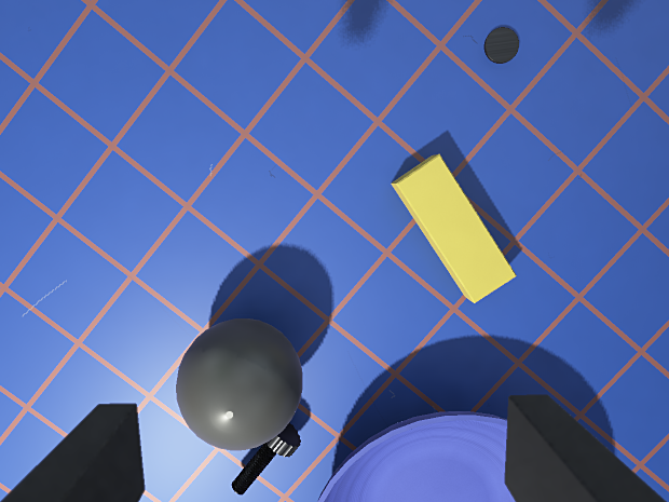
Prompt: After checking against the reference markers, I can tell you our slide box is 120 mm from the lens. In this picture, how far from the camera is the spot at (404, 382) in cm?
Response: The spot at (404, 382) sits about 27.4 cm away.

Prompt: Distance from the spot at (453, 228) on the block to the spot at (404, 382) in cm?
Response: I'd say 10.2 cm.

